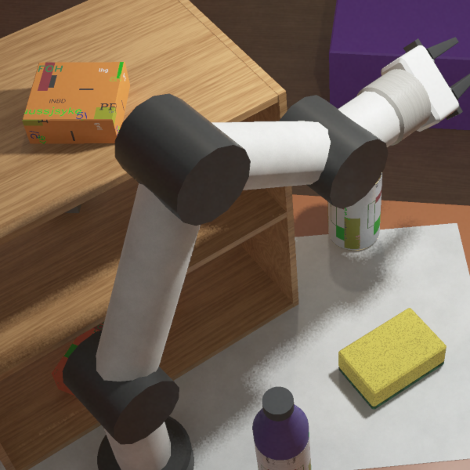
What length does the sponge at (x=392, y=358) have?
110 millimetres

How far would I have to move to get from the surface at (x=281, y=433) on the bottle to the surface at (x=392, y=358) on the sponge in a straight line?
210 millimetres

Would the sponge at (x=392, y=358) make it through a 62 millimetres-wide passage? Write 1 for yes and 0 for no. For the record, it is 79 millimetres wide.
0

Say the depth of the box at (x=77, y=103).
925 millimetres

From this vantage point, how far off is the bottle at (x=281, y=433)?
983 millimetres

